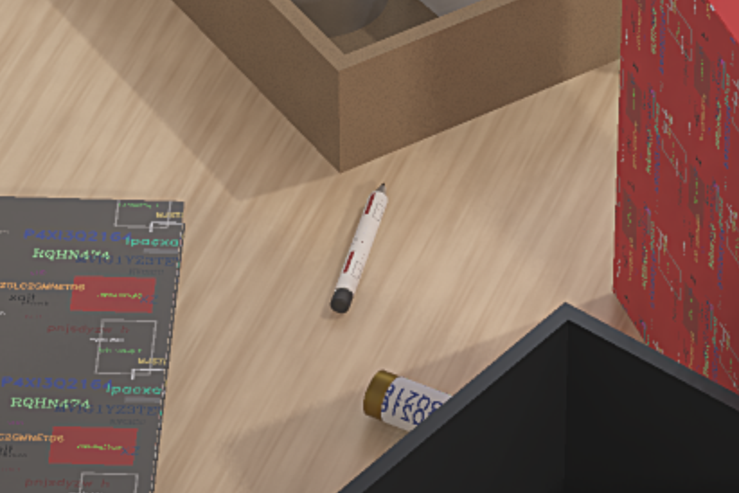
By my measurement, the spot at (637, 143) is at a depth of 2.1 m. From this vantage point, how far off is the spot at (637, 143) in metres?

2.1

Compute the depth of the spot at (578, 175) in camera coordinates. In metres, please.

2.24

